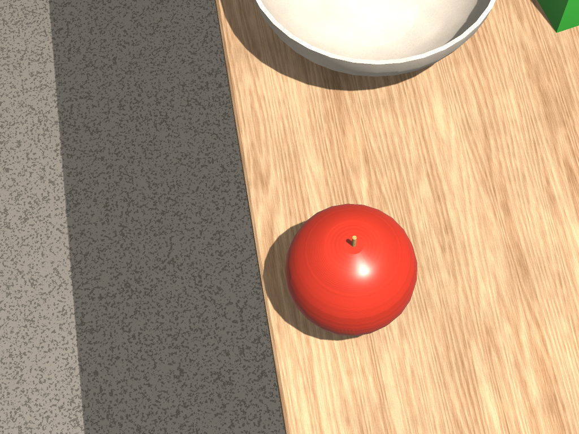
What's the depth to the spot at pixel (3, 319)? I'd say 65.4 inches.
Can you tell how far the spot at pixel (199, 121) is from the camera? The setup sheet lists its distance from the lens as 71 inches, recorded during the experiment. It's 71 inches away.
